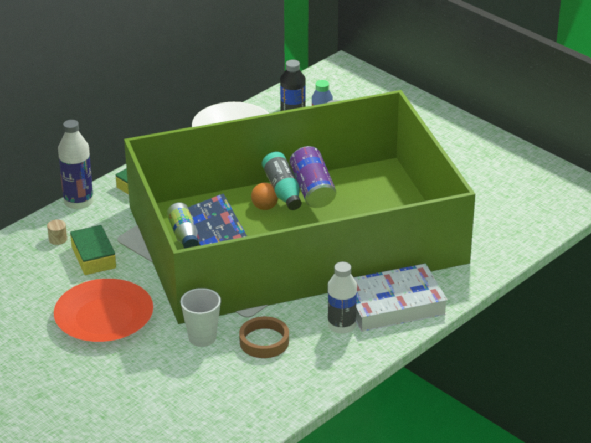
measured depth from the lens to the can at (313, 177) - 11 feet
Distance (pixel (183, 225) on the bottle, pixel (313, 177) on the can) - 1 foot
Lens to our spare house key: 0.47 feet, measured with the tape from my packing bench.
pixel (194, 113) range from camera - 13 feet
